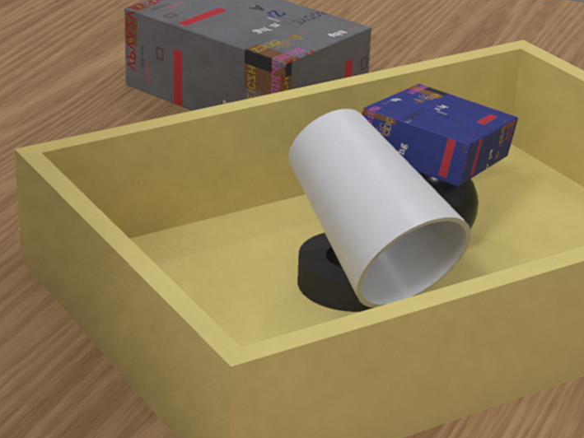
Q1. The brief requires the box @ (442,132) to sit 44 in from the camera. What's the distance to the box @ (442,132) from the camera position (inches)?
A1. 35 in

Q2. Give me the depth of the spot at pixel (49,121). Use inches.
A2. 43.4 in

